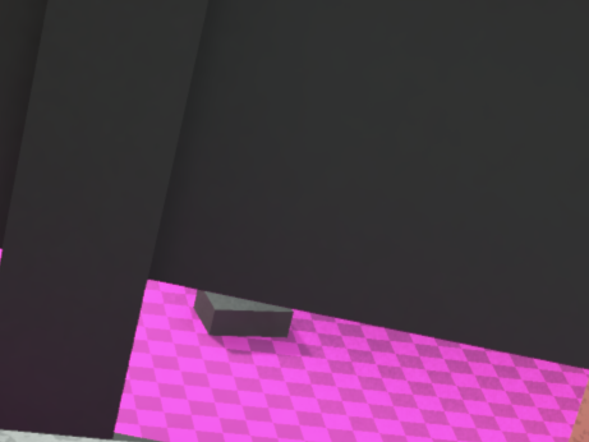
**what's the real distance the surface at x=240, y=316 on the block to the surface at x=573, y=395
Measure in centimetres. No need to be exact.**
Approximately 18cm.

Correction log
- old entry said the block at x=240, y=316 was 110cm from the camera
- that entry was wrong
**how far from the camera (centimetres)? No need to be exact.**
Approximately 106cm.

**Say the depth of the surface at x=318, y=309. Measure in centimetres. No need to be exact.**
Approximately 81cm.

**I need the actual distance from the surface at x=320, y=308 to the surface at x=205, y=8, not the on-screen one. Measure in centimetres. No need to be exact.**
Approximately 14cm.

